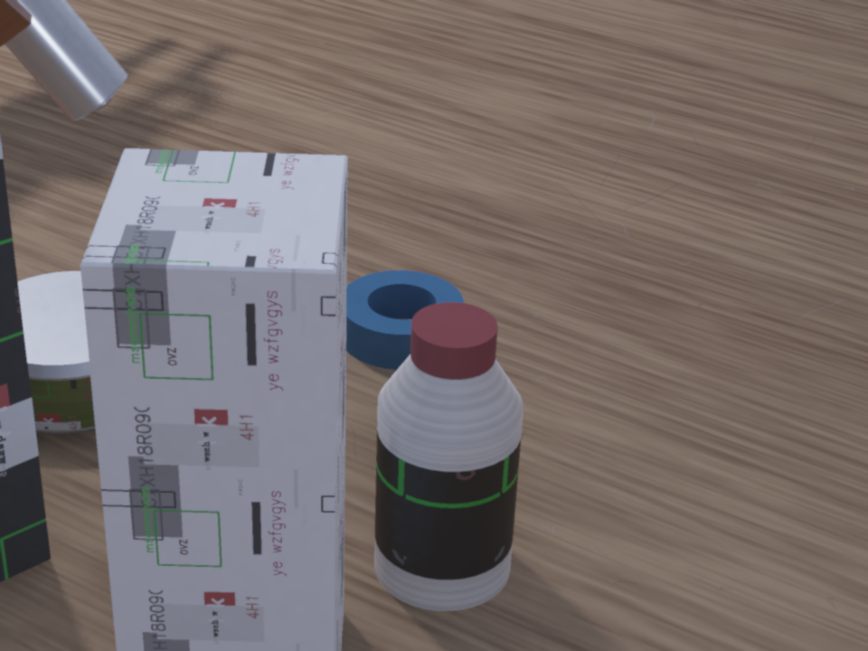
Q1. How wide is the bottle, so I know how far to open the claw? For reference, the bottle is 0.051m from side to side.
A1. 0.051m.

